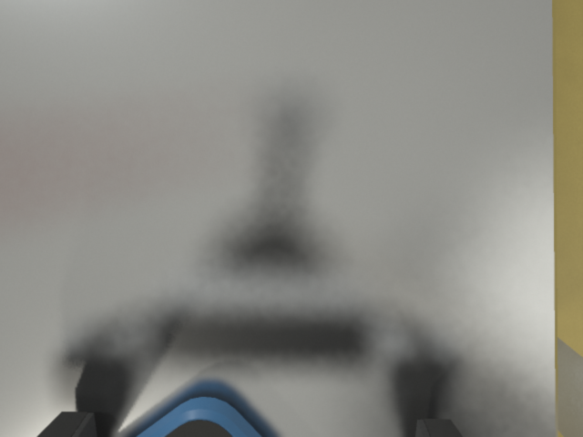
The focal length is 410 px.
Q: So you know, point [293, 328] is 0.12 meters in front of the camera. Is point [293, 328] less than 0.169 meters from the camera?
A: yes
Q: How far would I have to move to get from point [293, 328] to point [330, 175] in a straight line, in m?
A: 0.046 meters
